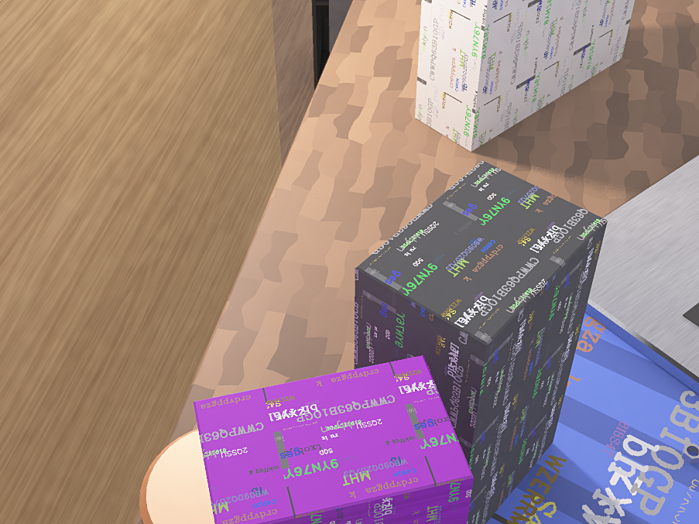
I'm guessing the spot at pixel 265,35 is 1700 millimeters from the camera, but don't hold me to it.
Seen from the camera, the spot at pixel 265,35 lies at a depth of 1194 millimeters.
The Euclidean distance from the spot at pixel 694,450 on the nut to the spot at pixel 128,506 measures 598 millimeters.
